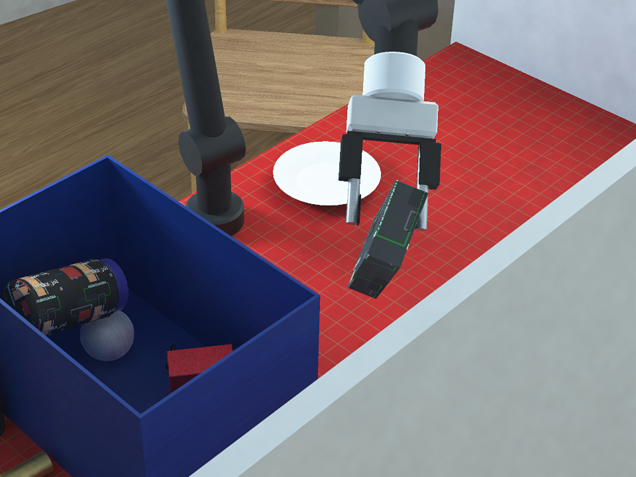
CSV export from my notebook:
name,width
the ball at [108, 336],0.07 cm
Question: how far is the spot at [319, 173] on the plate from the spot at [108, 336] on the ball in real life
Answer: 0.51 metres

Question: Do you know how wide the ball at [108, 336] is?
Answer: That 0.07 cm doesn't fit this picture. I'd estimate 0.07 metres.

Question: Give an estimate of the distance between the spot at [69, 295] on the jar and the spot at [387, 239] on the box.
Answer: 0.41 metres

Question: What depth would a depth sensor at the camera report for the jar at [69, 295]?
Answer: 1.43 metres

